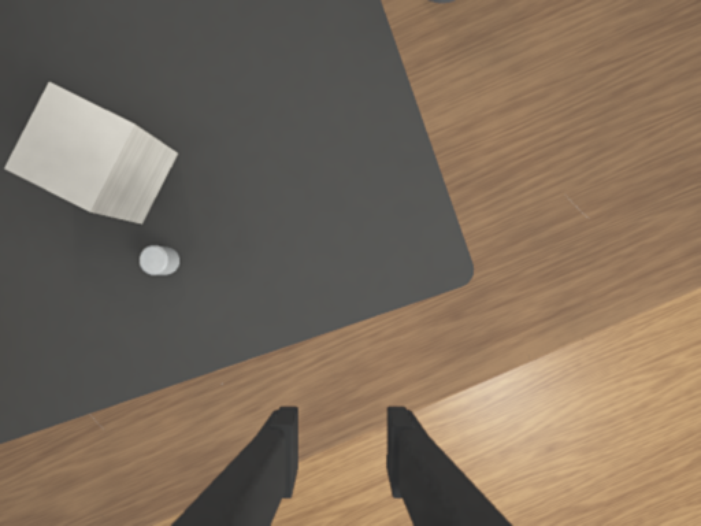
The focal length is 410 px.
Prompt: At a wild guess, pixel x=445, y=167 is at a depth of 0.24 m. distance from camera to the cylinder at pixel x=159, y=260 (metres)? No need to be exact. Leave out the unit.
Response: 0.29

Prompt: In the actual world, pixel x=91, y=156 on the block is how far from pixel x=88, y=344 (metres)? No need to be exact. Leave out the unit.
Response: 0.14

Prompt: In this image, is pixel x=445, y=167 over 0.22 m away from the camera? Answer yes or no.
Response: yes

